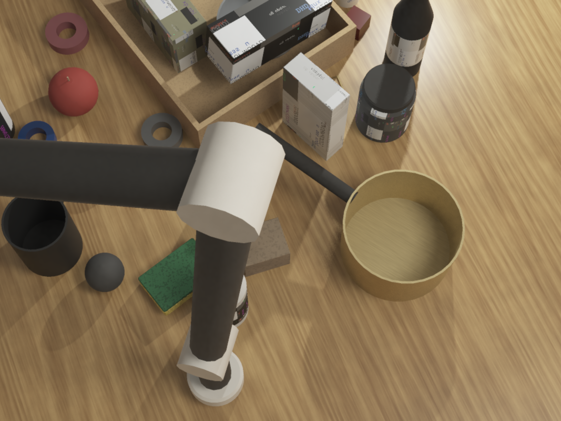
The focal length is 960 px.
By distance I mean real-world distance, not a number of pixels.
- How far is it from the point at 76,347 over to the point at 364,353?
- Somewhere around 410 mm.
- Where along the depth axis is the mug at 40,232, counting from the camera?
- About 1421 mm.
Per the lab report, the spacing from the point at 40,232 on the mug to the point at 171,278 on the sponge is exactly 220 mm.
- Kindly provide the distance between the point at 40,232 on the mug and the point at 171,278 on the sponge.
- I get 220 mm.
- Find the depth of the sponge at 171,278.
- That's 1391 mm.
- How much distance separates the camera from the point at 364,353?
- That's 1378 mm.
